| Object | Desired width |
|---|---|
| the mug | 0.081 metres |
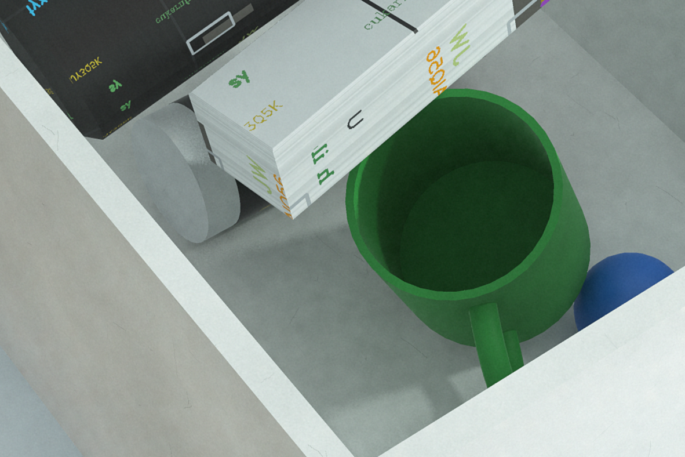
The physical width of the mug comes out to 0.096 metres.
